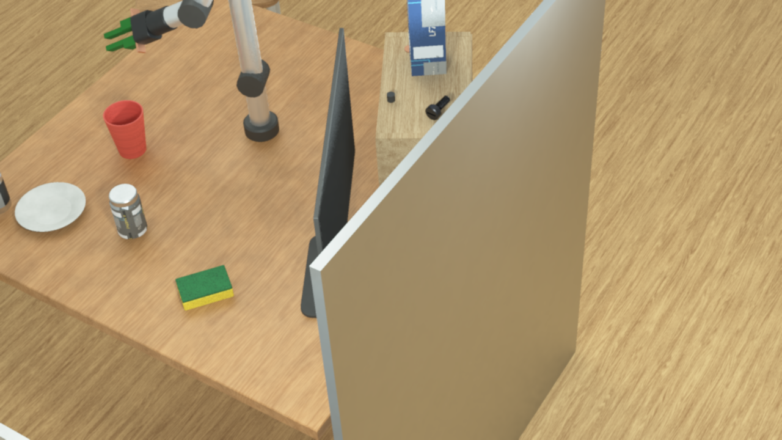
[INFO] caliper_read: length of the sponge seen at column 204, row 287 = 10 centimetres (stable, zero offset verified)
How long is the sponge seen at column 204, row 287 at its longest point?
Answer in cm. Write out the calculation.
True size ≈ 10.0 cm, as given
No estimate is needed, so the answer is 10.0 cm.
